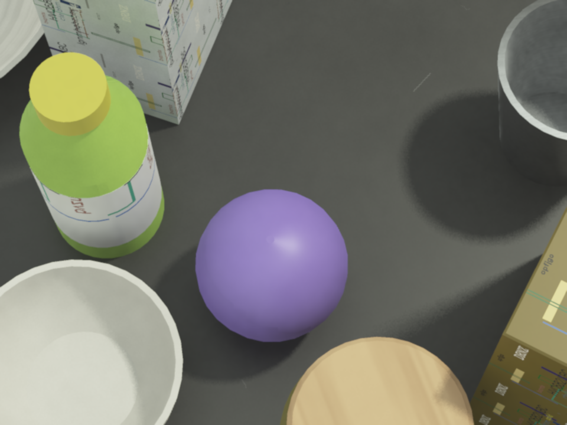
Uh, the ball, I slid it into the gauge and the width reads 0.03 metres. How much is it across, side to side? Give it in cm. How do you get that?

Actual span: about 3.0 cm (your figure)
So the width is 3.0 cm.
